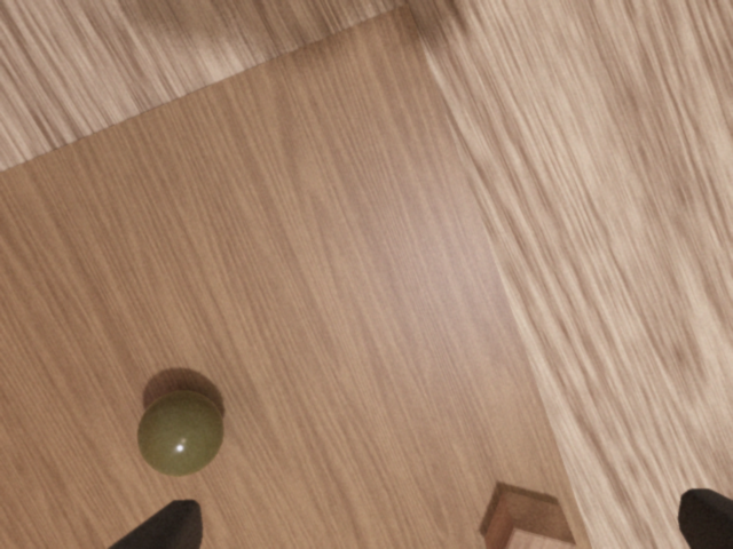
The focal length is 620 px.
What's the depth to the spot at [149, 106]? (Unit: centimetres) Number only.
31.2
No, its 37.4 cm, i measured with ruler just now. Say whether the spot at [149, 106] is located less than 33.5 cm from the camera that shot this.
No.
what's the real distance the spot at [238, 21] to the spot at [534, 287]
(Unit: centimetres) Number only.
24
